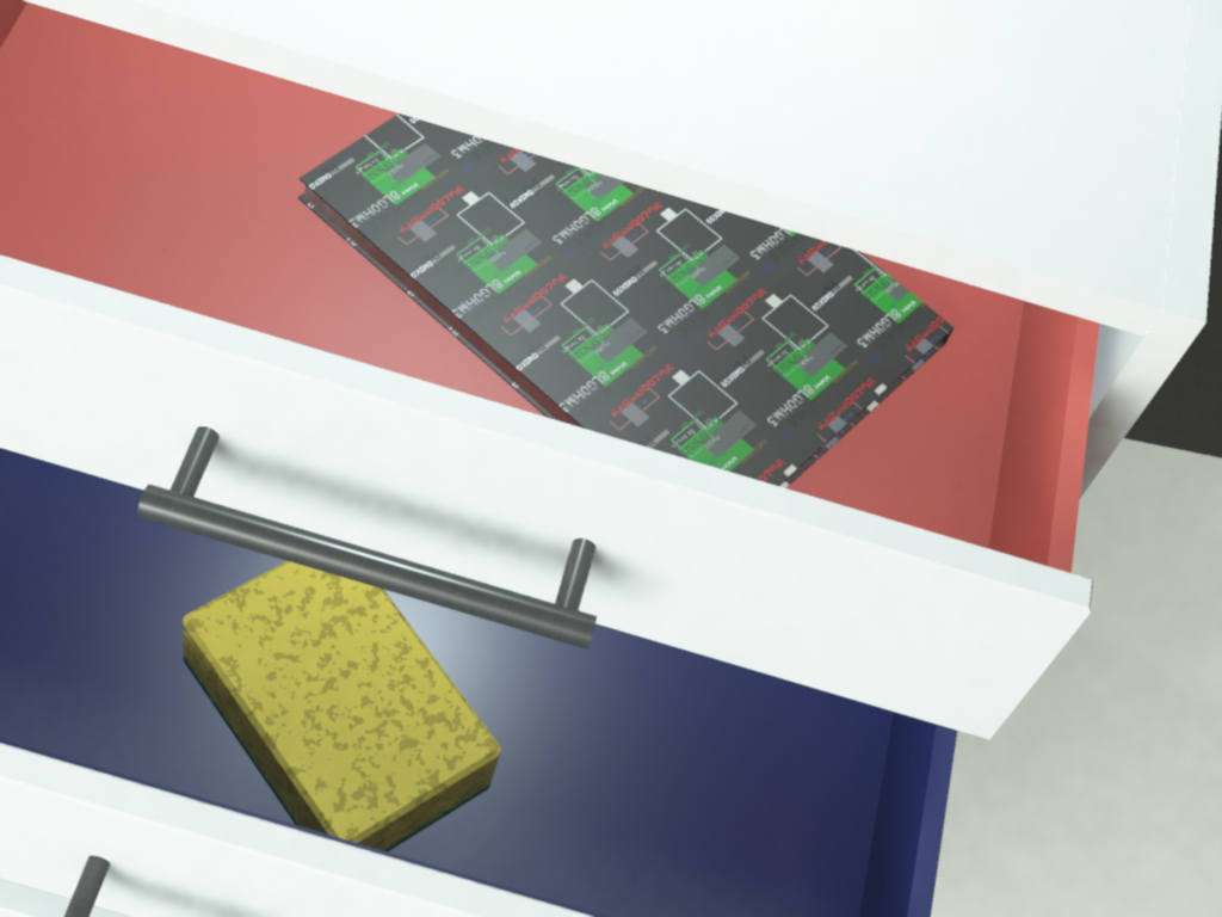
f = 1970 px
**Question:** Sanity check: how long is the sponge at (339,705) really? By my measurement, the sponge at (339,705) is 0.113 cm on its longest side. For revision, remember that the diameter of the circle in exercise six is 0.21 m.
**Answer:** Roughly 0.113 m. The 0.113 cm figure must have the wrong number or unit.

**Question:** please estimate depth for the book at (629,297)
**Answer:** 0.735 m

